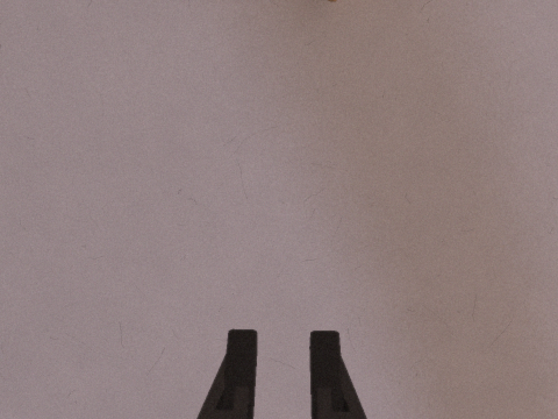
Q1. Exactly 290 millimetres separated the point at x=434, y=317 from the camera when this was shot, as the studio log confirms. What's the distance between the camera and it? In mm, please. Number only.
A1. 290

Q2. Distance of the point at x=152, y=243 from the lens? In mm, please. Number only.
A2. 268

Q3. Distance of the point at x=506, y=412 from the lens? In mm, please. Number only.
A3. 313

